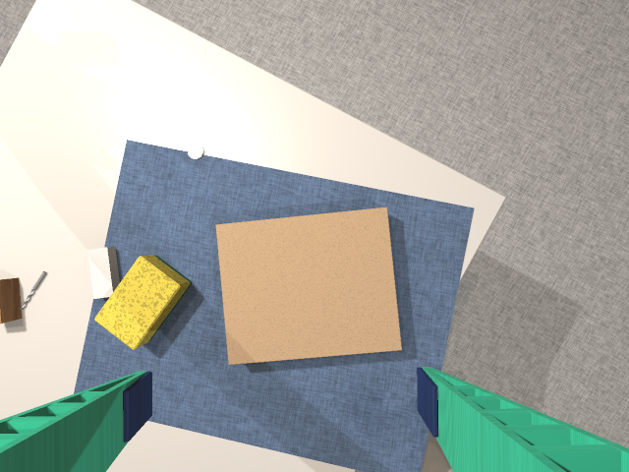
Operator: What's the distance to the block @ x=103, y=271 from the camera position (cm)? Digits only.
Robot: 45.4
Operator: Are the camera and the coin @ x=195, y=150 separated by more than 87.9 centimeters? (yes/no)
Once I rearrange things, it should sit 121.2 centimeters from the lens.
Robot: No.
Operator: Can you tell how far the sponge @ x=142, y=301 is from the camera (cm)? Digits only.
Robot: 42.7
